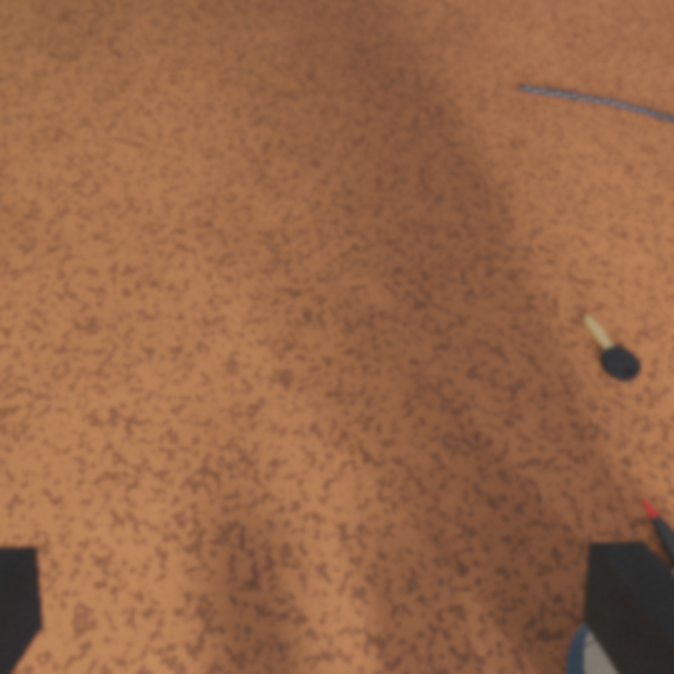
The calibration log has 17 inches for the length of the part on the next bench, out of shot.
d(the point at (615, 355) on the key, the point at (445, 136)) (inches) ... 6.9
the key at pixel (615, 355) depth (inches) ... 12.4
